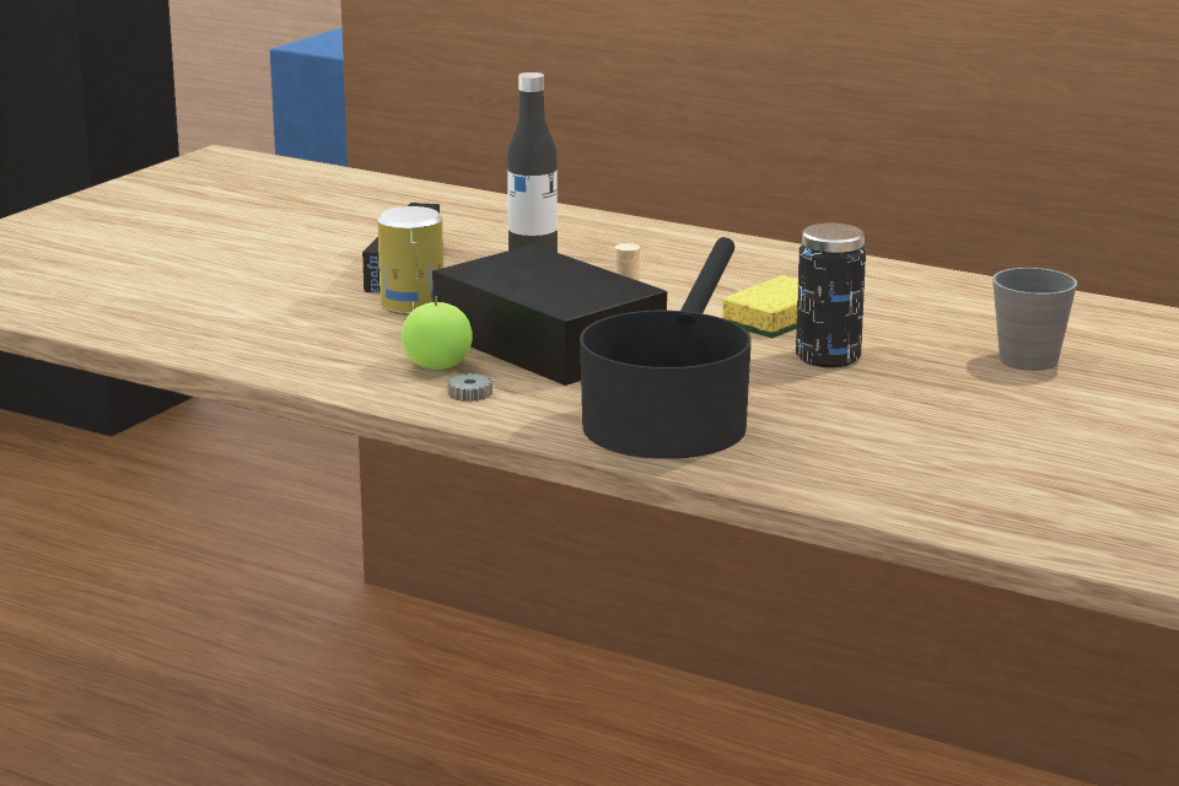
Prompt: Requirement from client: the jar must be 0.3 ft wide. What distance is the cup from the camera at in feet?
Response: approximately 7.9 ft

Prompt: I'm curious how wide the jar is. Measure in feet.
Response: approximately 0.2 ft

